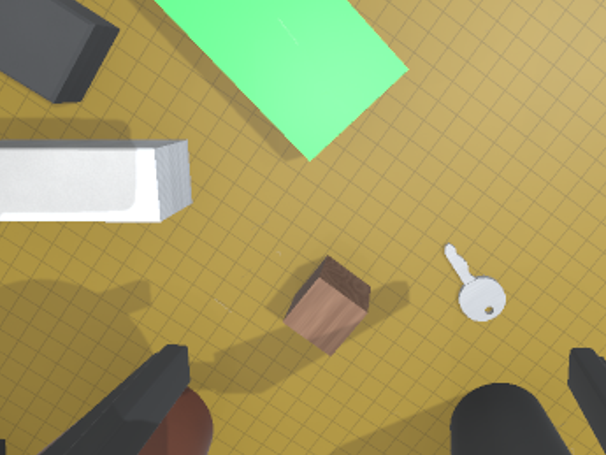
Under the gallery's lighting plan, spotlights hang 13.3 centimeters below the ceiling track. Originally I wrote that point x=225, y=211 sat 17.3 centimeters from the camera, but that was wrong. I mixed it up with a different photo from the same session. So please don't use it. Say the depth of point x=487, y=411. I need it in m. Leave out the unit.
0.2

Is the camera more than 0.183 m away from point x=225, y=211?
yes

